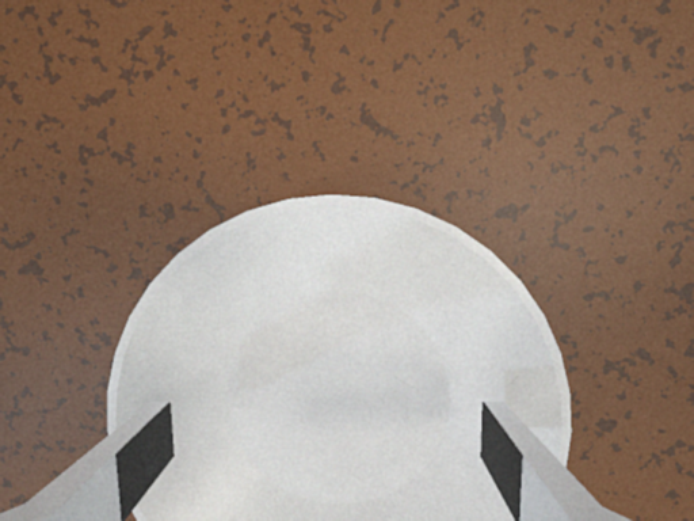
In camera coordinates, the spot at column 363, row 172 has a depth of 13.4 centimeters.
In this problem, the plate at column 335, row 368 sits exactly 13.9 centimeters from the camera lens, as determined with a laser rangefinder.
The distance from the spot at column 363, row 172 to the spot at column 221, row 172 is 5.6 centimeters.
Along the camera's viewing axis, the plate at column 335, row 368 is 13.9 centimeters out.
